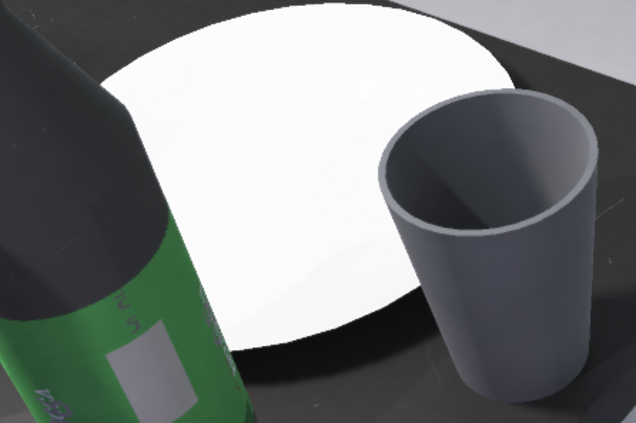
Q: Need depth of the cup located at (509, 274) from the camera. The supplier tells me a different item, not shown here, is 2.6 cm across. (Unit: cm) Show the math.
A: Physical size: about 7.2 cm
Opposite edges: (404, 245), (592, 245)
Apparent size = 592 - 404 = 188 px
Focal length: about 1380 px
Depth = focal length * physical size / apparent size = 1380 * 7.2 / 188 = 52.9 cm
